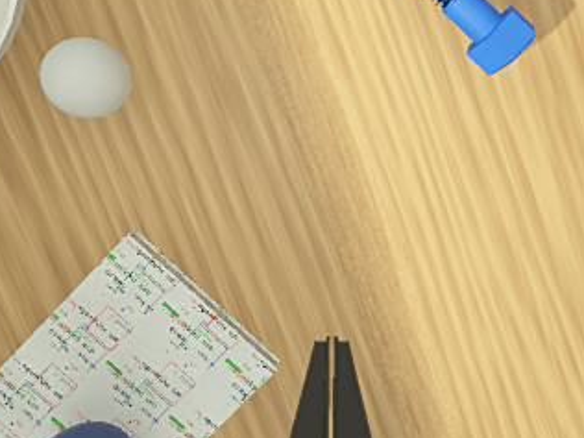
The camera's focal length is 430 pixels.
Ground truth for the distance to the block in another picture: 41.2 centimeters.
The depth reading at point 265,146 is 25.9 centimeters.
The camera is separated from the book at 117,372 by 29.1 centimeters.
